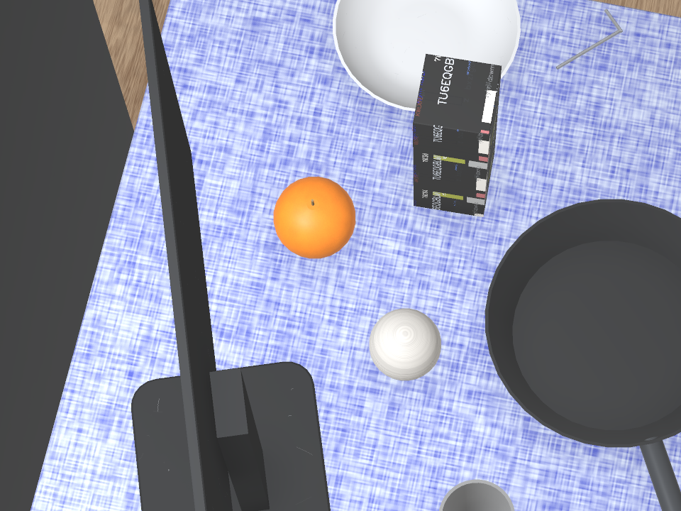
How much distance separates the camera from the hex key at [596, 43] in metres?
2.22m
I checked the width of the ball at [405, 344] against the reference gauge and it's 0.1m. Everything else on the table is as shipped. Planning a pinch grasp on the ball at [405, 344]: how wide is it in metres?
0.1m
